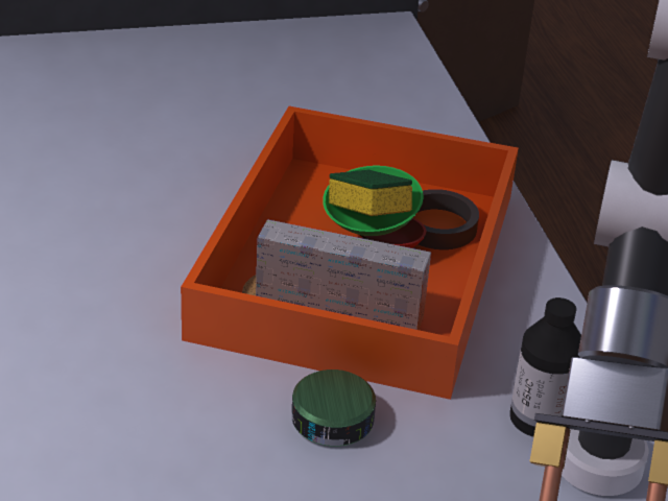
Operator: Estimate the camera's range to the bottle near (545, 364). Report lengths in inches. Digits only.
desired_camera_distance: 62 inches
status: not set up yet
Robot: 52
